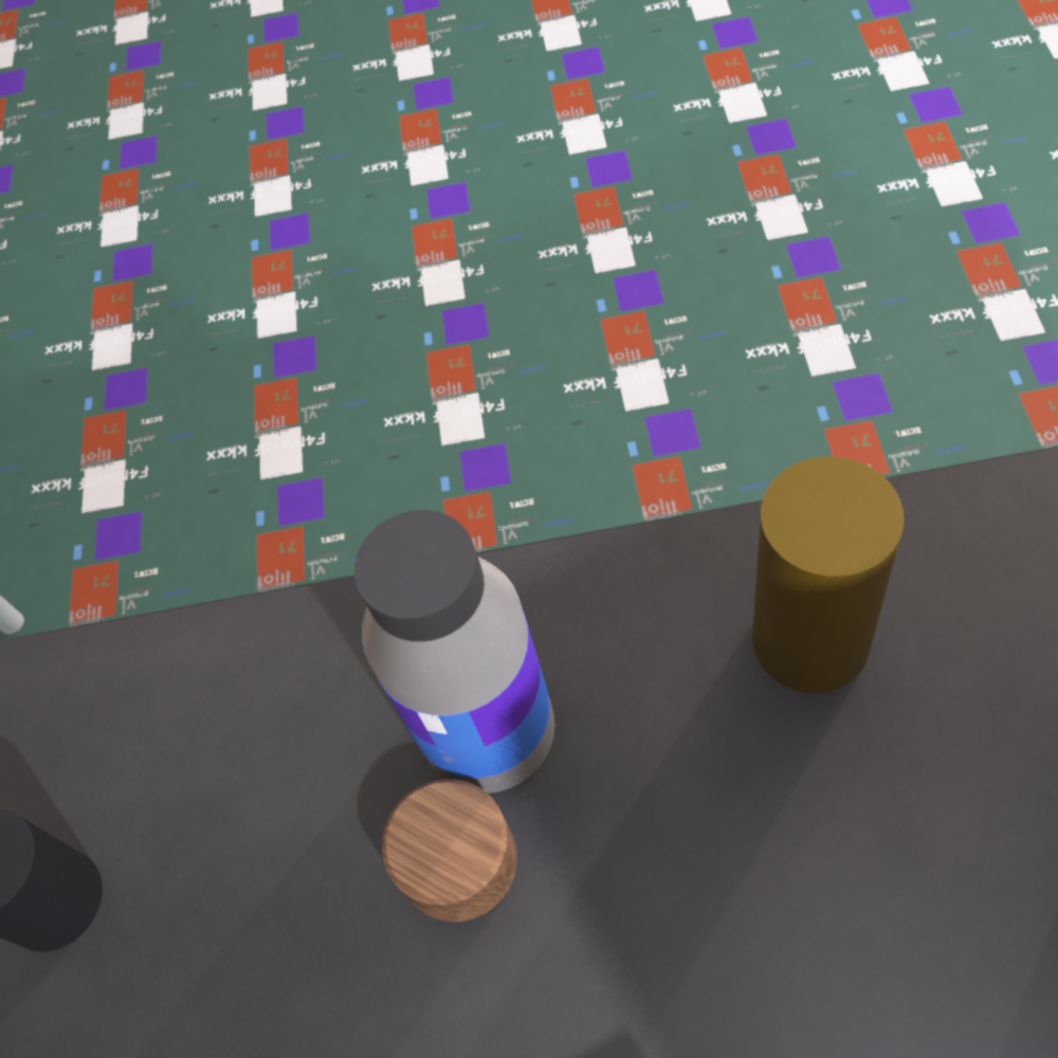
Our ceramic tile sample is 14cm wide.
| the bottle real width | 4cm |
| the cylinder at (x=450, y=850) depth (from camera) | 34cm |
